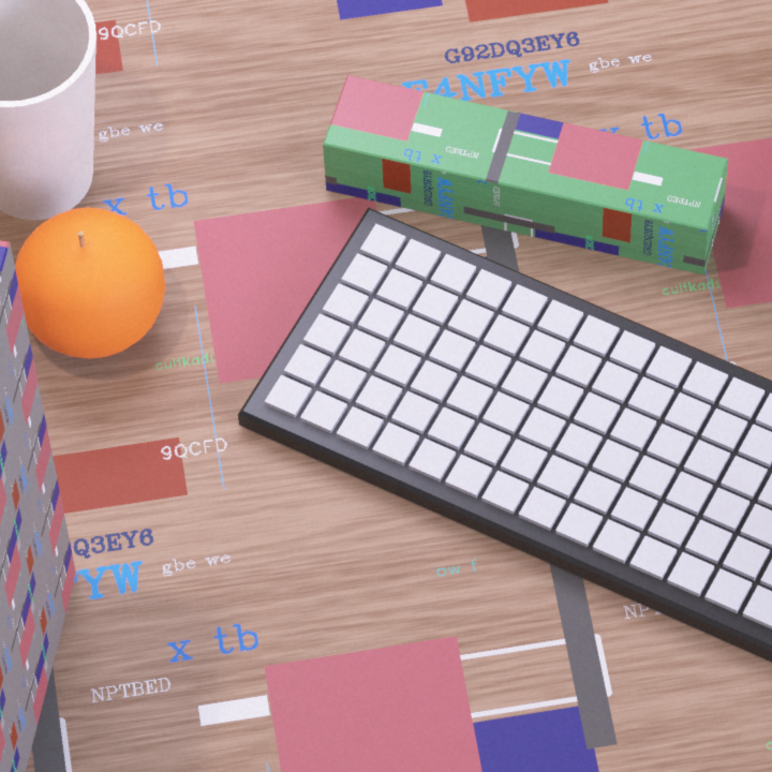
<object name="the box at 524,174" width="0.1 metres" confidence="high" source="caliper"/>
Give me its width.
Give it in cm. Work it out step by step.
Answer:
Actual span = 10.0 cm (your figure)
There's nothing to calculate: the width is 10.0 cm.
